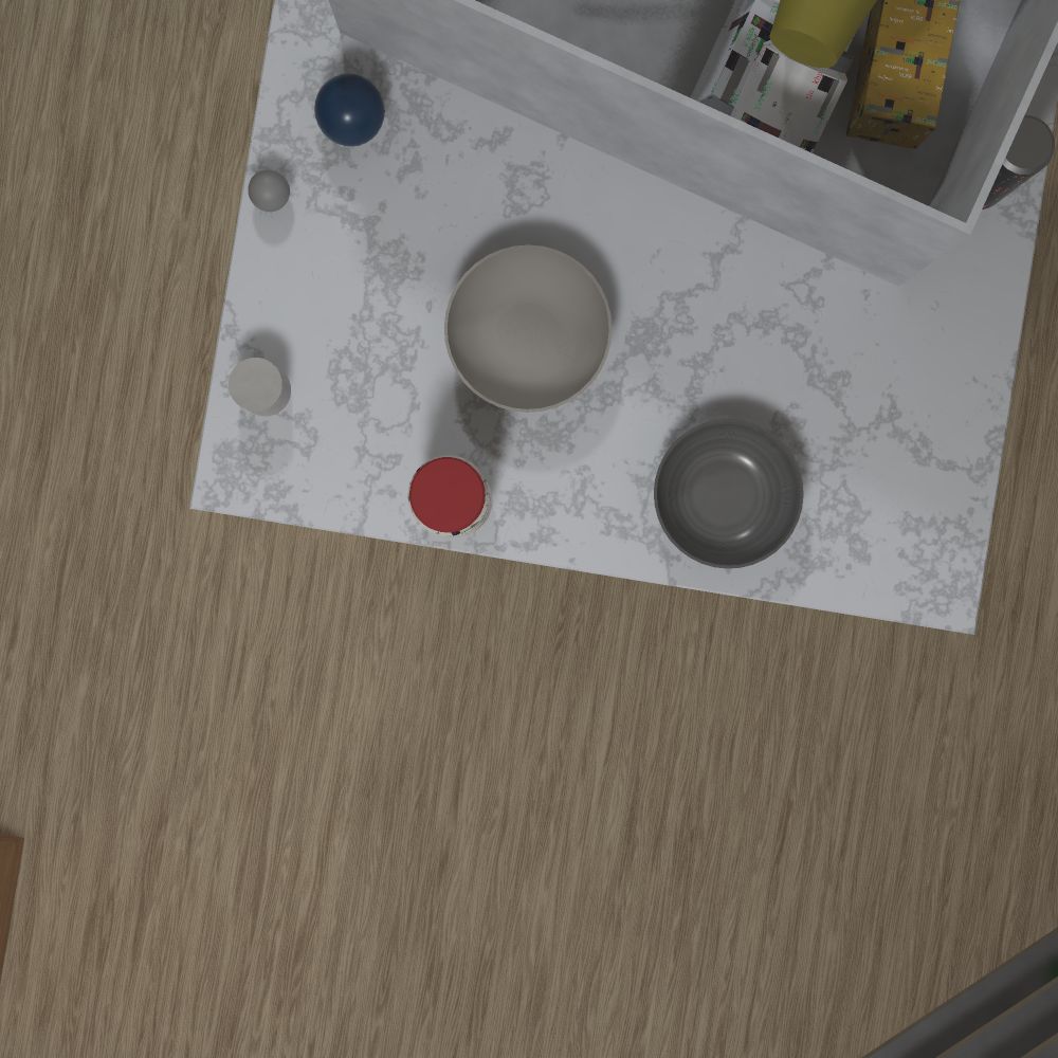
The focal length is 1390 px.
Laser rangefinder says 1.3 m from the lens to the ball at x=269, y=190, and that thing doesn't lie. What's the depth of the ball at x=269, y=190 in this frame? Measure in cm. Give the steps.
Distance ~ 130.0 cm (as stated)
Answer: 130.0 cm
